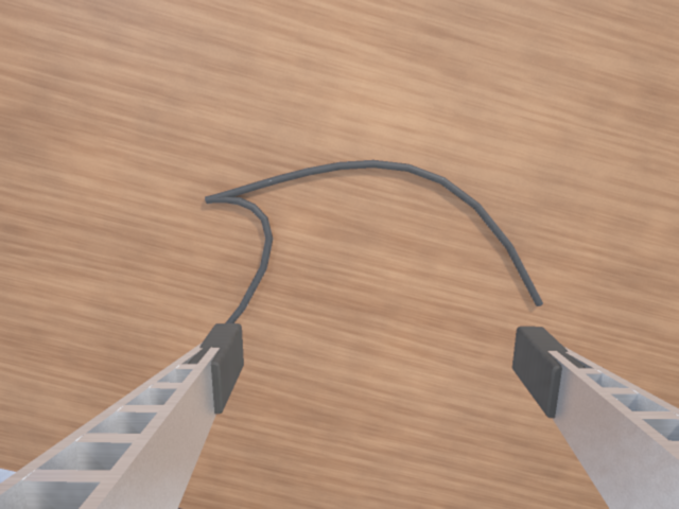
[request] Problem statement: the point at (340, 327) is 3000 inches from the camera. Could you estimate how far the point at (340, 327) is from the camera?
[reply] 3000 inches can't be right. It looks like about 13.7 inches.
